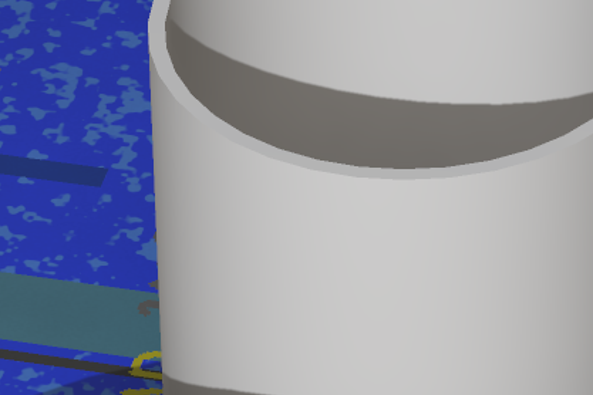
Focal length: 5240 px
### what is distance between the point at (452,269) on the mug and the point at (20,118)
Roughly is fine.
16 centimetres

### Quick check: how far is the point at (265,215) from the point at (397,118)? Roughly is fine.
9 centimetres

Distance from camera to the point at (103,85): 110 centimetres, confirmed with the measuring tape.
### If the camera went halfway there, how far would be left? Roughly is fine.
55 centimetres

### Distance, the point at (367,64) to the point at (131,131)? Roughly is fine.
8 centimetres

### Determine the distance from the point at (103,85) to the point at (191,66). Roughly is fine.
11 centimetres

